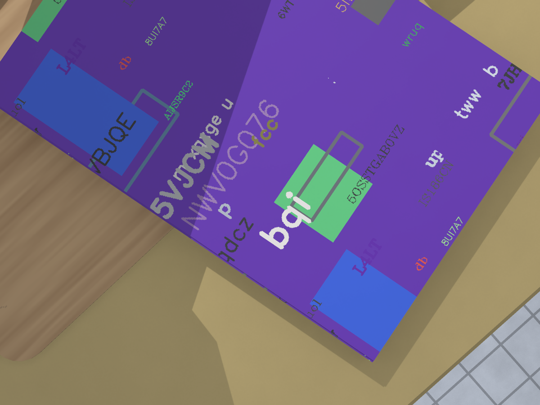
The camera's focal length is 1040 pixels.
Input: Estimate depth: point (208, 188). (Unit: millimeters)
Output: 498 mm.
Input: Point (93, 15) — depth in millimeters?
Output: 502 mm.
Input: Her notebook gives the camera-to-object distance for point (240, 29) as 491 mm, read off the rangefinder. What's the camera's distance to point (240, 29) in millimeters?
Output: 491 mm.
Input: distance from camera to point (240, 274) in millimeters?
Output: 505 mm.
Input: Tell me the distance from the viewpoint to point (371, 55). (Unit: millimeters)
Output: 490 mm.
